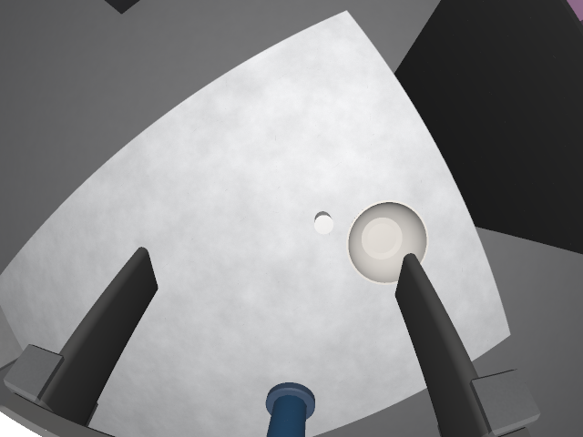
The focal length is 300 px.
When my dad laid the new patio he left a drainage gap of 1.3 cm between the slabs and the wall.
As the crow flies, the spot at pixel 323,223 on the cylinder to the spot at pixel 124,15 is 155 cm.
